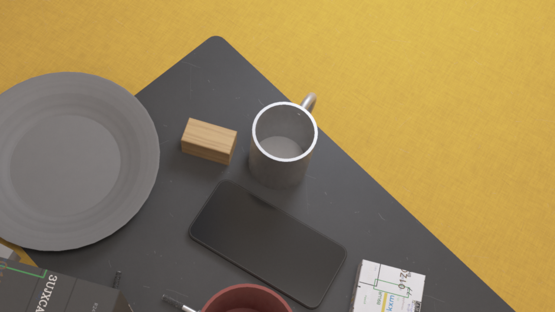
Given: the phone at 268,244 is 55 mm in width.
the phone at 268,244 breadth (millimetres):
55
